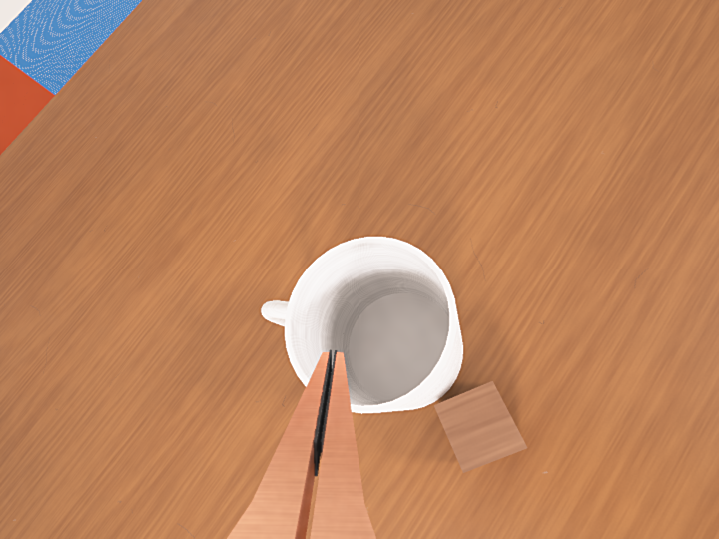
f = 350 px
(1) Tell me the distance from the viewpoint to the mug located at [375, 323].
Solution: 26.3cm
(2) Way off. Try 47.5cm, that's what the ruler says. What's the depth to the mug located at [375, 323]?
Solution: 47.5cm
